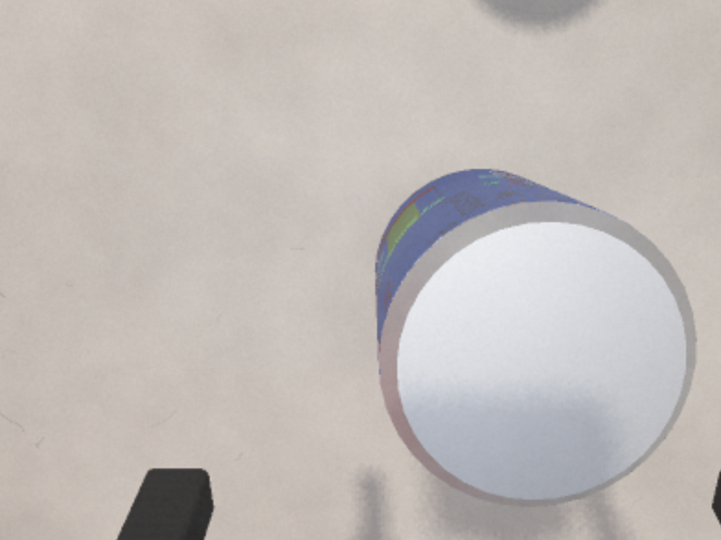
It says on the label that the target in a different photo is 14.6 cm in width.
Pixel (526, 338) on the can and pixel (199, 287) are 14.7 cm apart.
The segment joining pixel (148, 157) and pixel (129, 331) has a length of 6.3 cm.
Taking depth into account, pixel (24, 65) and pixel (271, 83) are 8.2 cm apart.
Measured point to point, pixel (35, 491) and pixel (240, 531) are 7.8 cm apart.
